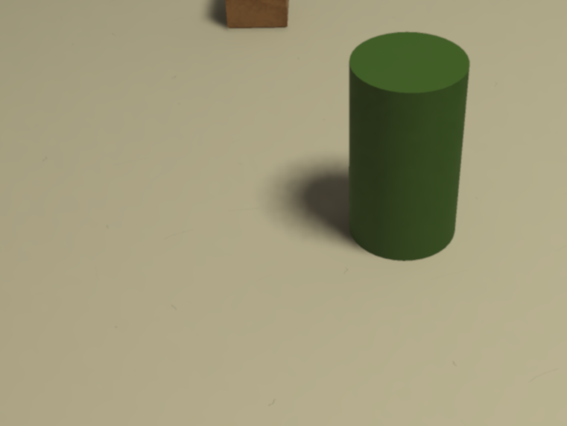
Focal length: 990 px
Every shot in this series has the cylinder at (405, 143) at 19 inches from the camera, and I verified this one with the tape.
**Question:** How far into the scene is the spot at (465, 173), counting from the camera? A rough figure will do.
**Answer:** about 23 inches

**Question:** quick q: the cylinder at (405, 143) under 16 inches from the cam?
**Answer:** no

